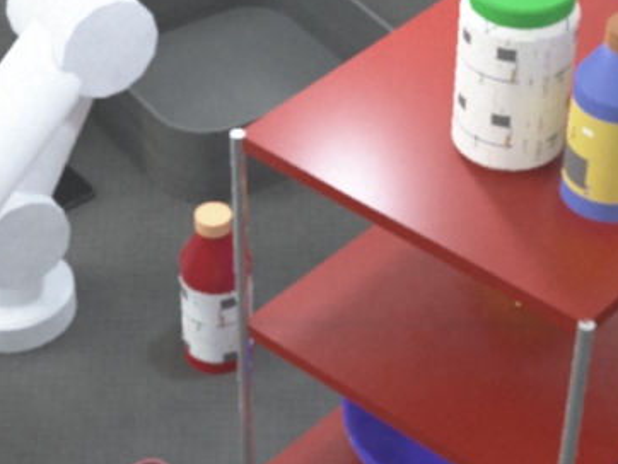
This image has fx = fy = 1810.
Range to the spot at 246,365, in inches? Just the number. 54
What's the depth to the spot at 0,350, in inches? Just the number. 63
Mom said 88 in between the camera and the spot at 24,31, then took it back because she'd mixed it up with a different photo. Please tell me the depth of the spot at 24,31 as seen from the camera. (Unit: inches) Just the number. 58
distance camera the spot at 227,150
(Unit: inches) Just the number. 68
